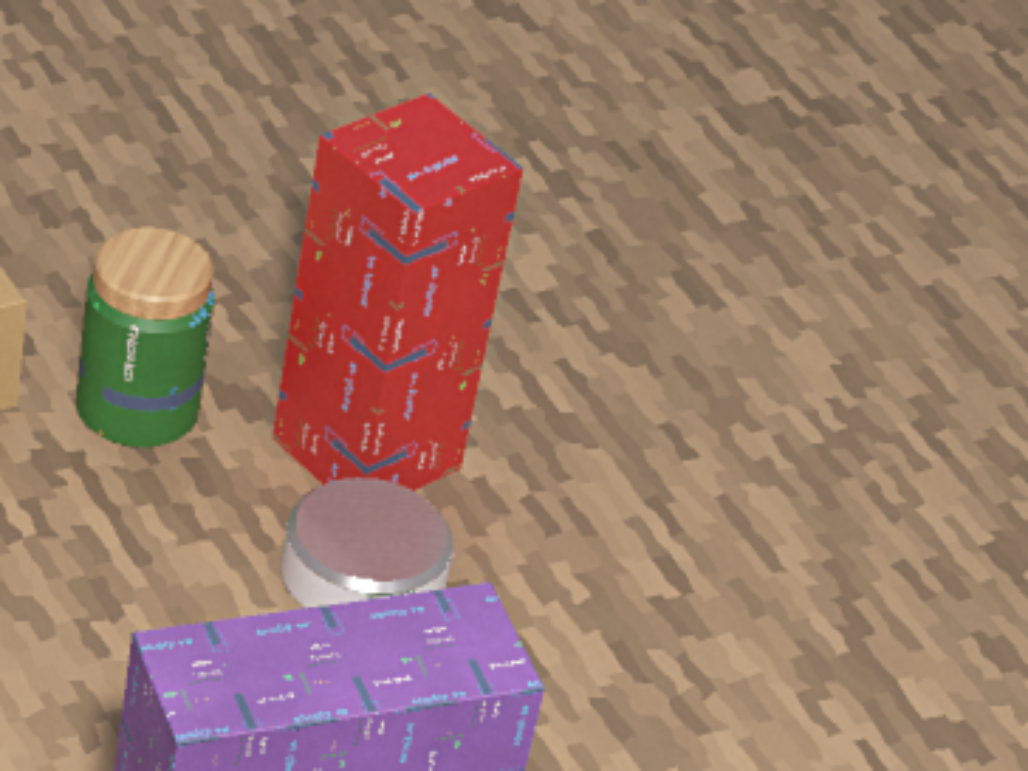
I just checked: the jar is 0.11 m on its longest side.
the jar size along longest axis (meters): 0.11
